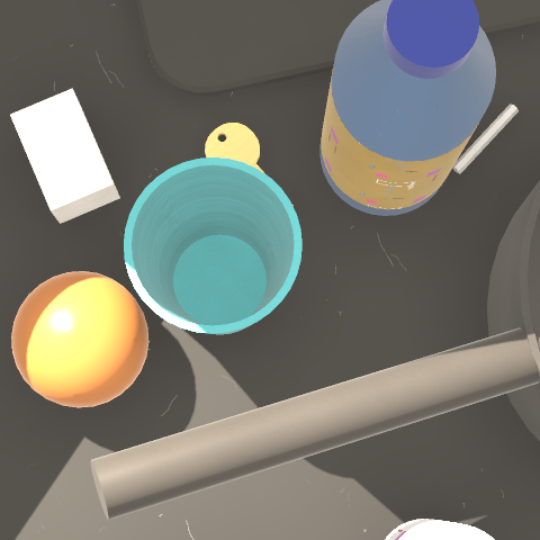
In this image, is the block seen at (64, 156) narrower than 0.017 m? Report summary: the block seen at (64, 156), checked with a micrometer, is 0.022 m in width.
no

